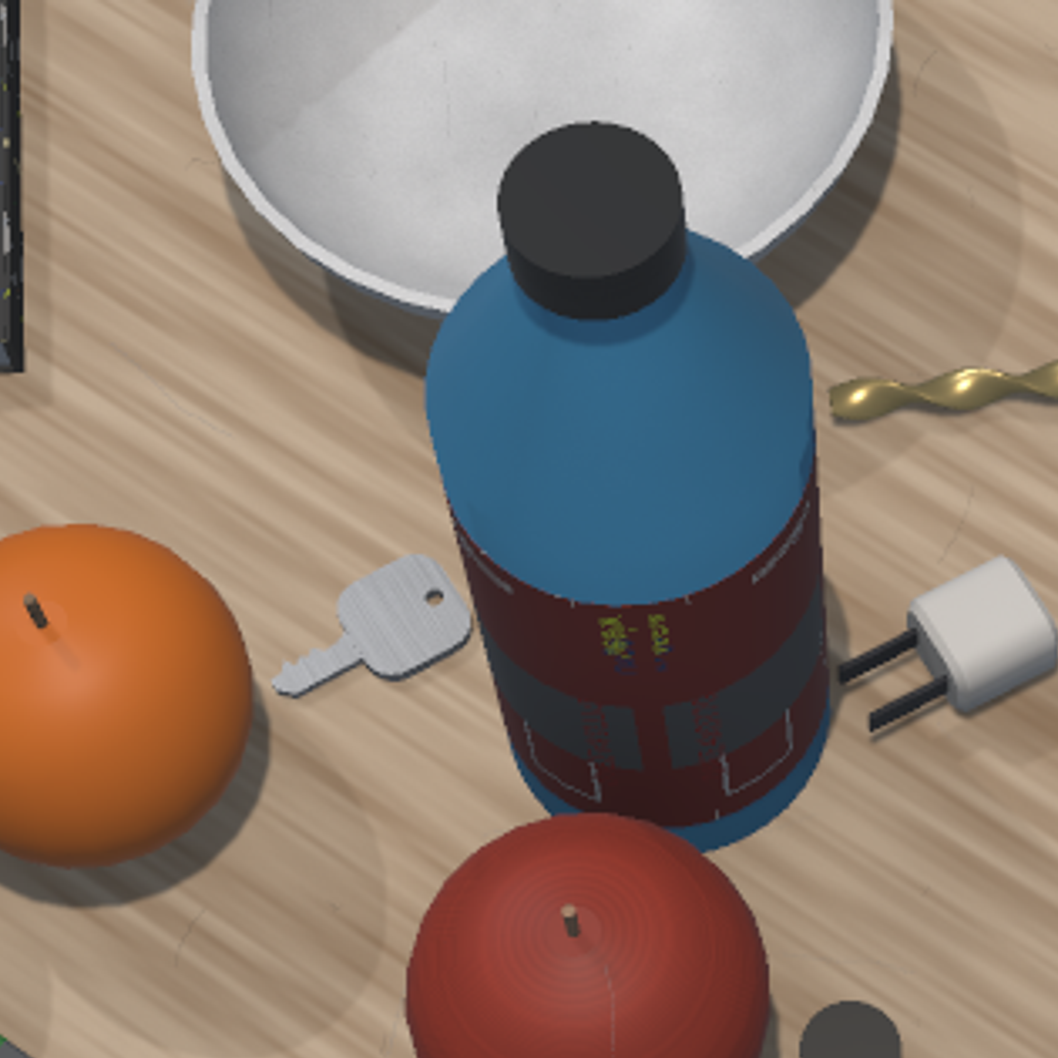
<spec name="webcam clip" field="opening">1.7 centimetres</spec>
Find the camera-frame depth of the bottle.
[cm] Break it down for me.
Actual size ≈ 6.6 cm
Edge pixels: (449, 498), (818, 476)
Size in the image = √((818 - 449)² + (498 - 476)²) = 370 px
Focal length ≈ 3470 px
Distance from the camera = focal length × actual size / size in the image = 3470 × 6.6 / 370 = 61.9 cm
